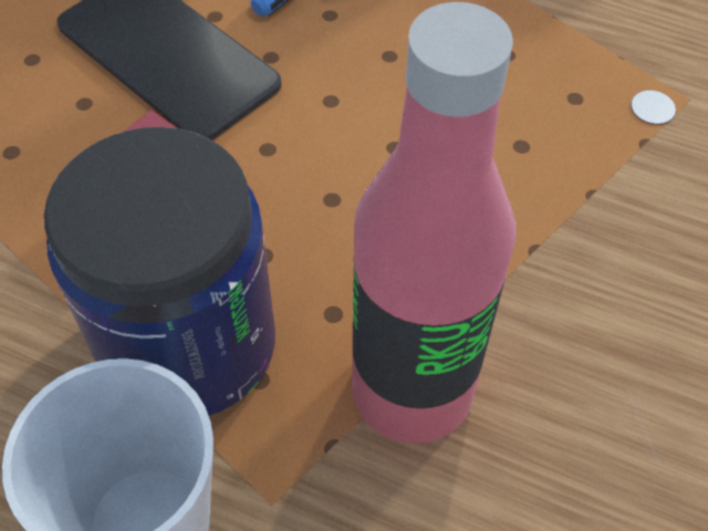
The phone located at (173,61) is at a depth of 58 centimetres.
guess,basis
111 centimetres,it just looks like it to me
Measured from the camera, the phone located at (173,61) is 58 centimetres away.
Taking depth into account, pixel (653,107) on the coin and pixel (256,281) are 29 centimetres apart.
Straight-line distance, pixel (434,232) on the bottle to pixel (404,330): 6 centimetres.
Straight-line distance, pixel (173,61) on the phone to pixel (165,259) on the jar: 25 centimetres.
